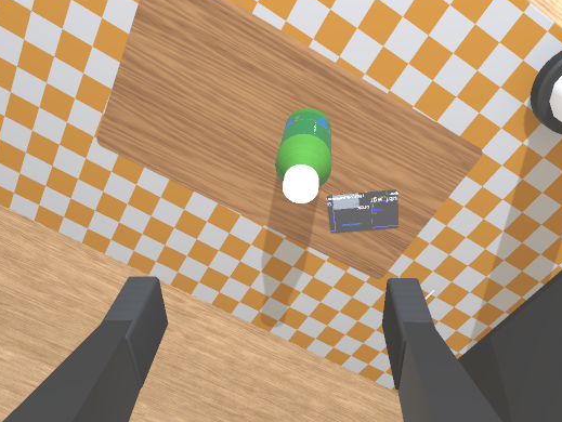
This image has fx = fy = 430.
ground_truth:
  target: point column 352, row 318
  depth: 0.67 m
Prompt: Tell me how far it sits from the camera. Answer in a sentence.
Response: The depth of point column 352, row 318 is 0.67 m.

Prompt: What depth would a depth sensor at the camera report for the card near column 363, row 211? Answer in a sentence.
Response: The distance between the lens and the card near column 363, row 211 is 0.57 m.

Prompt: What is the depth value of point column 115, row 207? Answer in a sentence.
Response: Relative to the camera, point column 115, row 207 sits at a depth of 0.61 m.

